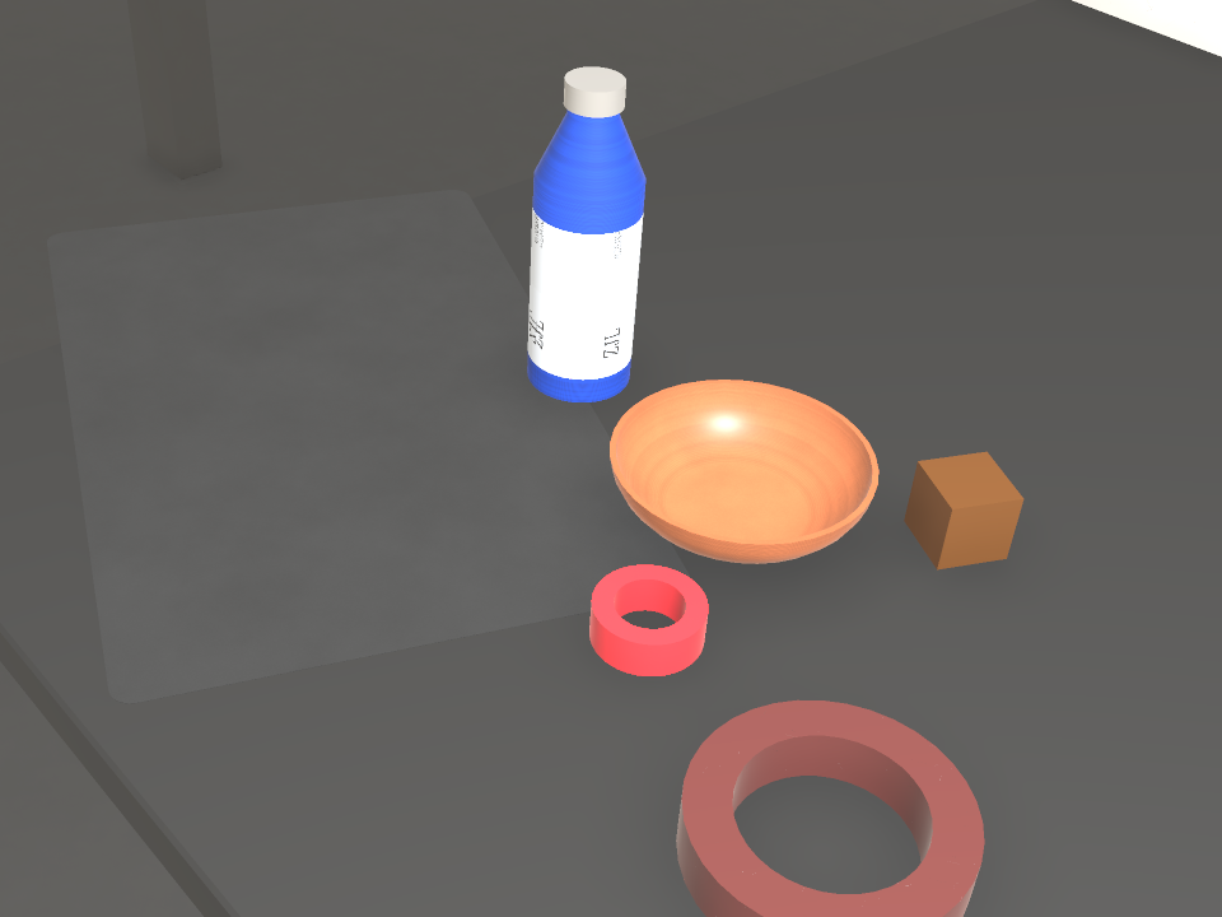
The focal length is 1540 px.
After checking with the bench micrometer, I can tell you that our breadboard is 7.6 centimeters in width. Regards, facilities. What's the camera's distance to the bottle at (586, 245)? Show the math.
Real size ≈ 5.5 cm
Endpoints: (532, 232), (640, 236)
Size in pixels = √((640 - 532)² + (236 - 232)²) = 108 px
Distance from the camera = focal length × real size / size in pixels = 1540 × 5.5 / 108 = 78.4 cm
